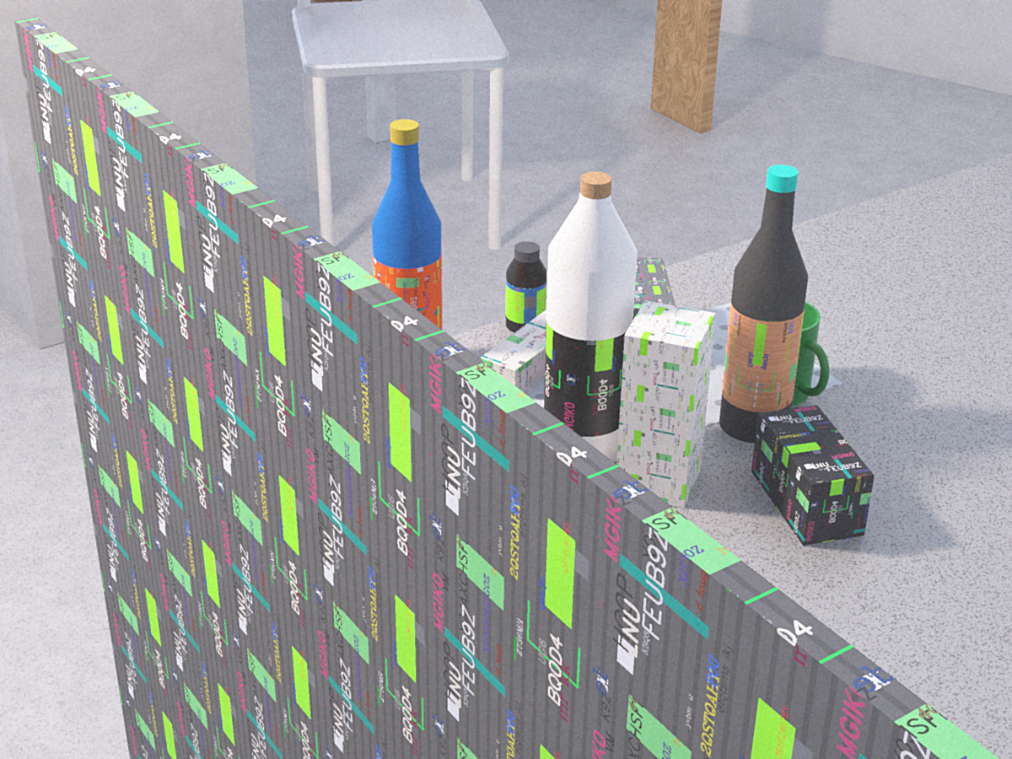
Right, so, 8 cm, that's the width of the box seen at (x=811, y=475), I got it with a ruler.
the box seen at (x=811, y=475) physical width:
8 cm
